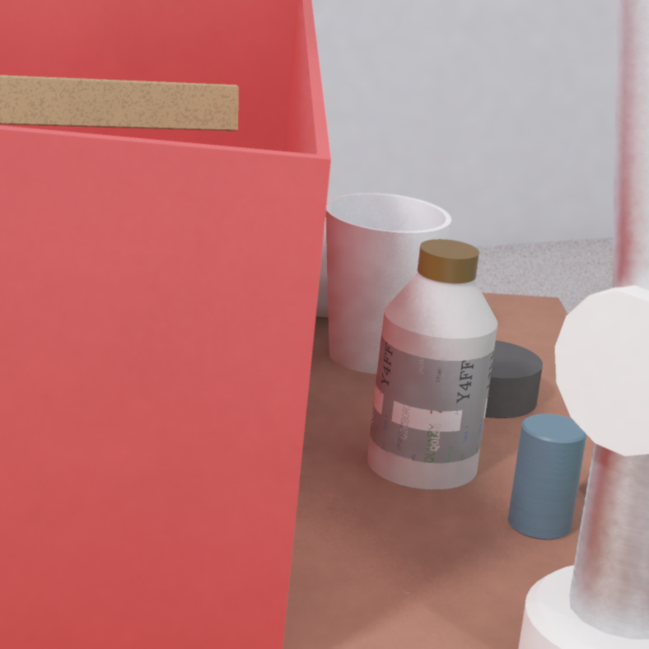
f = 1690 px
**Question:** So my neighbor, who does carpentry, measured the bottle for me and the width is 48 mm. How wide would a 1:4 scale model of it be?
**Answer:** 12 mm

